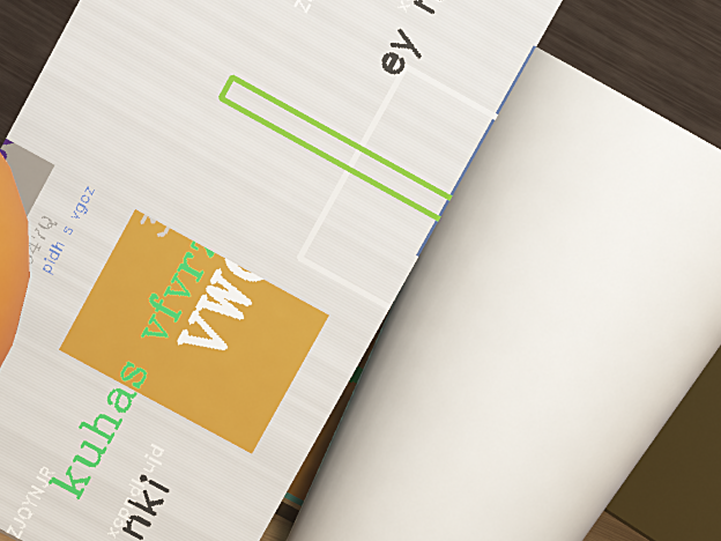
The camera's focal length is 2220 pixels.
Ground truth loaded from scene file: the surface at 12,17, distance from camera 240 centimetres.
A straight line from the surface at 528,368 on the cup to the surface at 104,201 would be 6.6 centimetres long.
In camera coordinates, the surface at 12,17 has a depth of 240 centimetres.
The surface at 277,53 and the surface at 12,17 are 217.4 centimetres apart.
